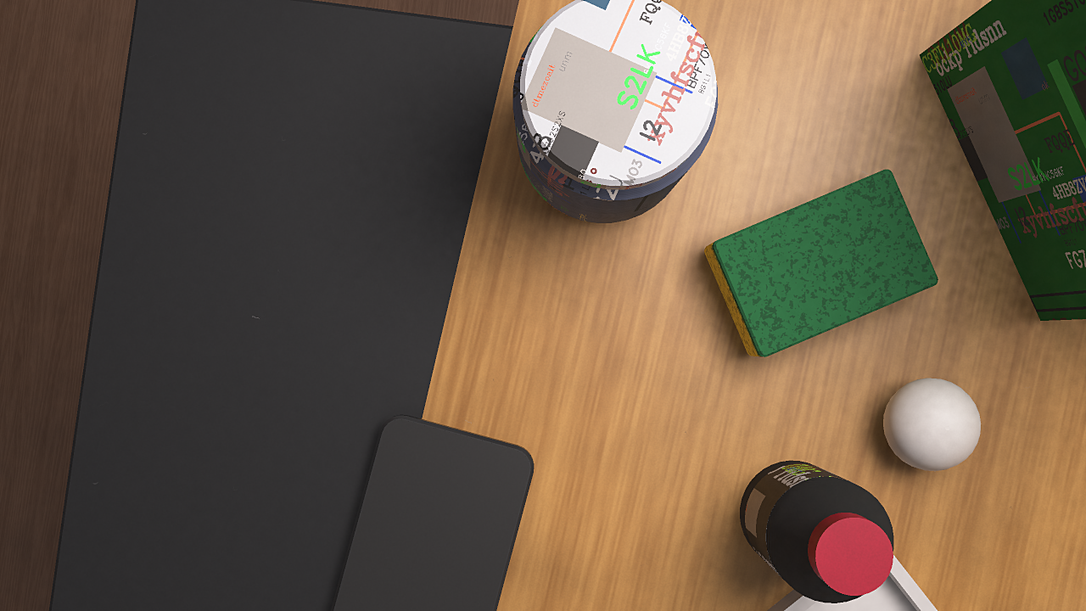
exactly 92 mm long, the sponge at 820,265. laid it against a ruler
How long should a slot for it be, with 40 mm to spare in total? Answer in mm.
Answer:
132 mm
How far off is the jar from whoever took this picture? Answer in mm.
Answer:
445 mm
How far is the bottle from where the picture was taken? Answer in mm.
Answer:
454 mm
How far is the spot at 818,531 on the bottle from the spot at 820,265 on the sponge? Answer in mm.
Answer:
131 mm
